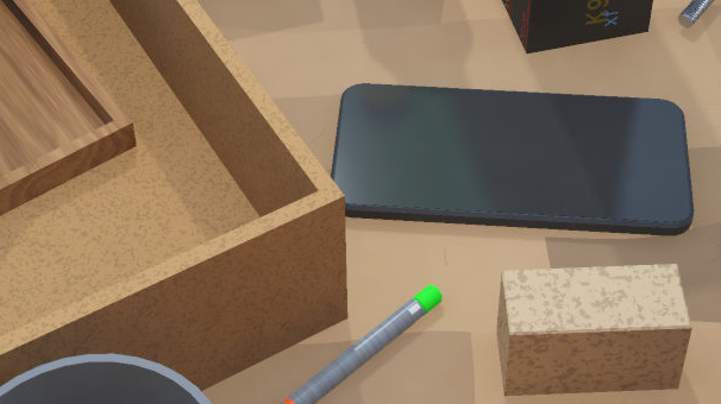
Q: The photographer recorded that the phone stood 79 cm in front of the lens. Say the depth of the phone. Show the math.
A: Distance from the camera ≈ 79.0 cm, as given
No estimate is needed, so the answer is 79.0 cm.
